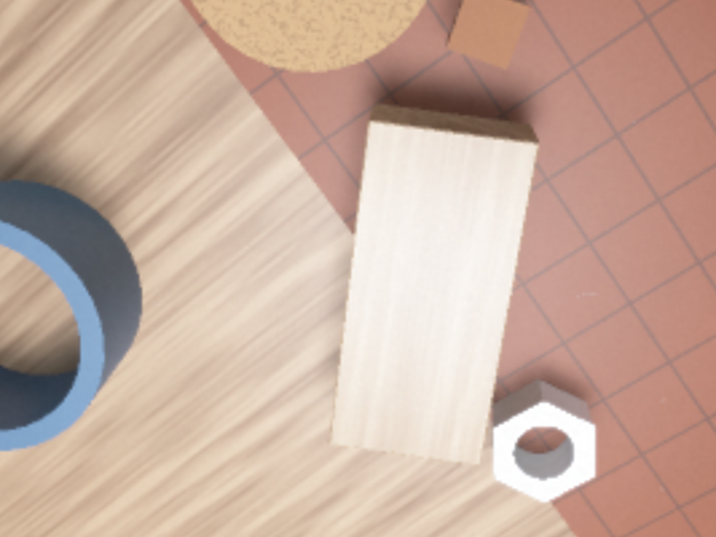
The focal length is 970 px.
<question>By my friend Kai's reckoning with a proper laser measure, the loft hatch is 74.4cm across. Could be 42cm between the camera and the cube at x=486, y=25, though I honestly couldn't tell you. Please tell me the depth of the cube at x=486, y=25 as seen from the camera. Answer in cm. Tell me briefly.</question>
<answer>32.7cm from the camera.</answer>
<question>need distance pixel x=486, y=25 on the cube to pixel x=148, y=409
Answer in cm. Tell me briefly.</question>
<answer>Around 21.2cm.</answer>
